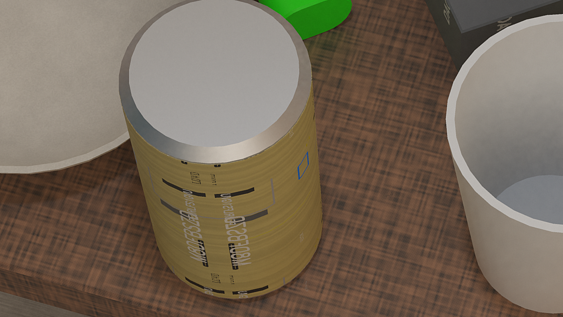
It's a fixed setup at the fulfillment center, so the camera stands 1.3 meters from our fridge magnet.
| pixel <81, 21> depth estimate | 0.818 meters |
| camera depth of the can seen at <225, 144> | 0.654 meters |
